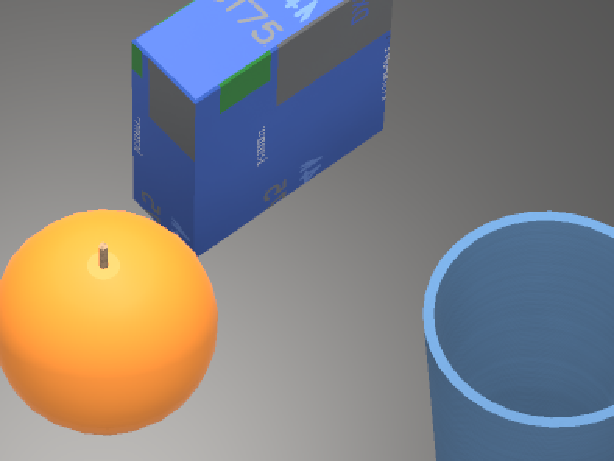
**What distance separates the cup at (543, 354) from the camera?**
4 feet

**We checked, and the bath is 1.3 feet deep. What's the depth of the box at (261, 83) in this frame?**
4.1 feet

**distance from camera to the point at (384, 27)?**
4.2 feet

